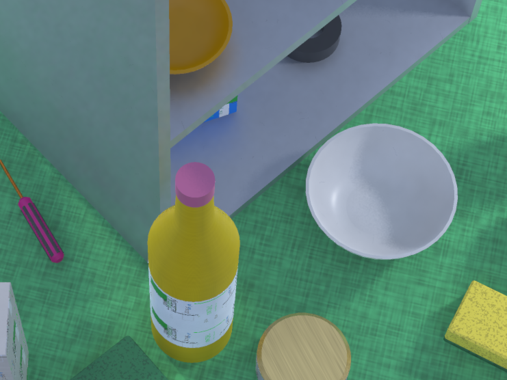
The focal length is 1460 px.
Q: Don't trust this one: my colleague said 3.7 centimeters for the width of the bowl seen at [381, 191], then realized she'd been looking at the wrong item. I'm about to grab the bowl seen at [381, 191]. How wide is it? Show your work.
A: Depth ≈ 138.3 cm
Edge pixels: (306, 191), (457, 191)
Apparent size = 457 - 306 = 151 px
True size = depth · apparent size / focal length = 138.3 · 151 / 1460 = 14.3 cm
